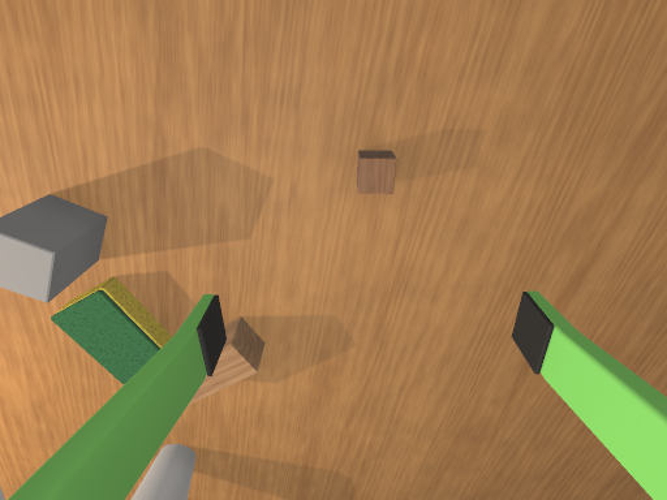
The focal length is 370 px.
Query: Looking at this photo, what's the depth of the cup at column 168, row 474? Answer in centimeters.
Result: 49.6 cm
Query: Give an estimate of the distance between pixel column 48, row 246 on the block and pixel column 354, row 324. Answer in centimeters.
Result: 30.6 cm
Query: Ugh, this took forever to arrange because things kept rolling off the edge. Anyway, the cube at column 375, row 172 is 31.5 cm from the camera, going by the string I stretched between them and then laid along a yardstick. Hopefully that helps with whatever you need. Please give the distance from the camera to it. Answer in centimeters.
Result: 31.5 cm
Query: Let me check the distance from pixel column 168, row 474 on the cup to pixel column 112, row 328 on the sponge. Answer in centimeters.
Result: 22.6 cm
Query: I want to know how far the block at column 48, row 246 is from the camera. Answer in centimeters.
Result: 30.1 cm
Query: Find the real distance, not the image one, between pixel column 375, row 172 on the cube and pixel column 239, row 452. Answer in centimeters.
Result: 44.8 cm
